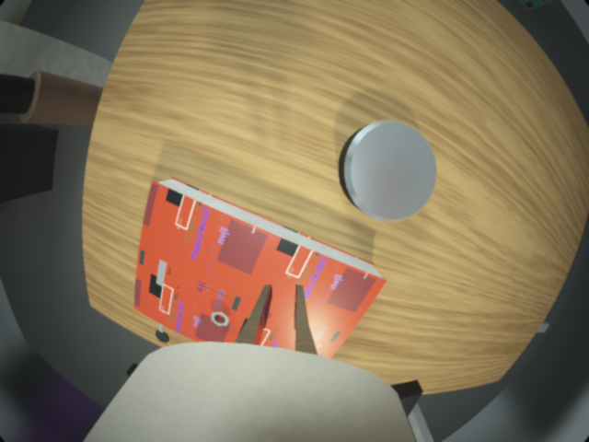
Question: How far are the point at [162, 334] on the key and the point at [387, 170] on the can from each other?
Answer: They're about 32.7 cm apart.

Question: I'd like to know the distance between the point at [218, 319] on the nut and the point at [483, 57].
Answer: 42.4 cm

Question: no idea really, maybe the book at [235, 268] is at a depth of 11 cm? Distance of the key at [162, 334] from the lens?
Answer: The key at [162, 334] sits about 24.5 cm away.

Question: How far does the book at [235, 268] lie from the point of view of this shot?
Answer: I'd estimate 18.1 cm.

